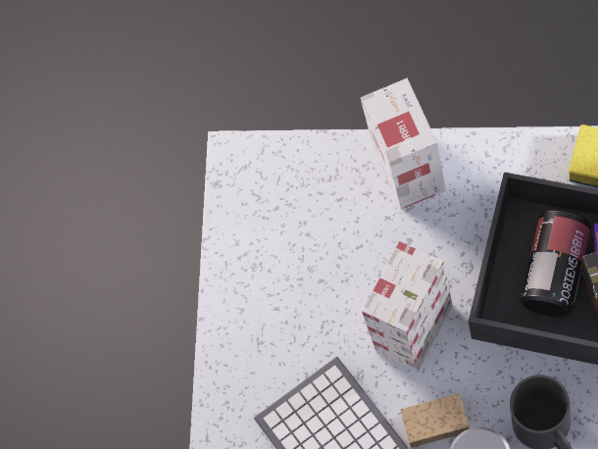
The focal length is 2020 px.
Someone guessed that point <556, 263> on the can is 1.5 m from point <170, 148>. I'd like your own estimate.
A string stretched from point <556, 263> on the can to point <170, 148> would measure 1.3 m.
